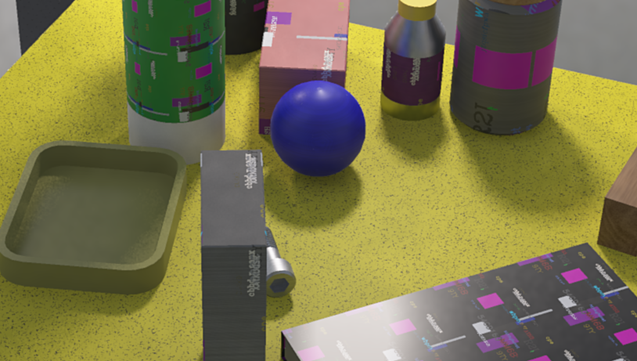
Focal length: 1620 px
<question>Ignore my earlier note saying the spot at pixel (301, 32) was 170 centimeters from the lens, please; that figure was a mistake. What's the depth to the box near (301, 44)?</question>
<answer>~126.9 centimeters.</answer>
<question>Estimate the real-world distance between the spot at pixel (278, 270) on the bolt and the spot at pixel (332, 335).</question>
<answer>~7.4 centimeters.</answer>
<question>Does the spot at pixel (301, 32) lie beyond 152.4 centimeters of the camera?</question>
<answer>No.</answer>
